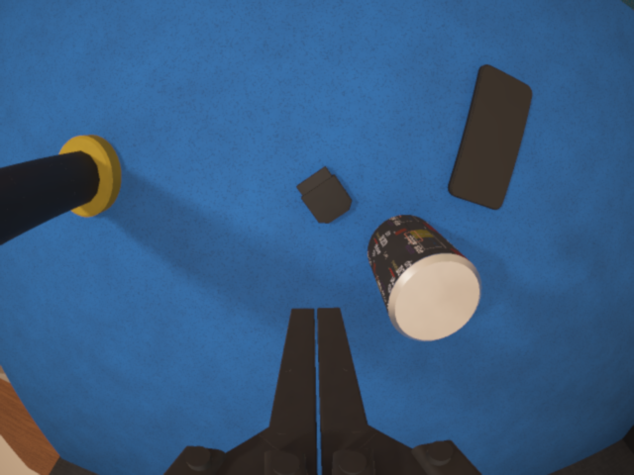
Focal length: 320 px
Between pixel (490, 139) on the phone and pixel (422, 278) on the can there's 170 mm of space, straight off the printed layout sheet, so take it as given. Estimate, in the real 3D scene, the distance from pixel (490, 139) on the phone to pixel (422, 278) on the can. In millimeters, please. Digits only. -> 170
